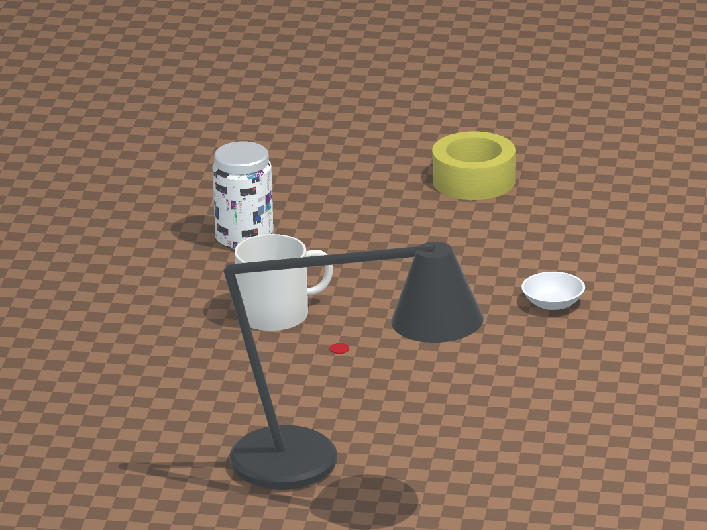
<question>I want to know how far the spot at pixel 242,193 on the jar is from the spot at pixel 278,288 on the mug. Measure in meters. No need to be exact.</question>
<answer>0.2 m</answer>
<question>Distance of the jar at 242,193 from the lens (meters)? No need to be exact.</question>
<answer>4.6 m</answer>
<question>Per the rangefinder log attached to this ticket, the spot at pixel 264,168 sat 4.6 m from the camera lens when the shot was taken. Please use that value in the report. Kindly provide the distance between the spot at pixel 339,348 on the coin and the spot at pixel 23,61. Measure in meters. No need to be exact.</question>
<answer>1 m</answer>
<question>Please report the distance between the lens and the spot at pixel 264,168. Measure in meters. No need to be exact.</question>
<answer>4.6 m</answer>
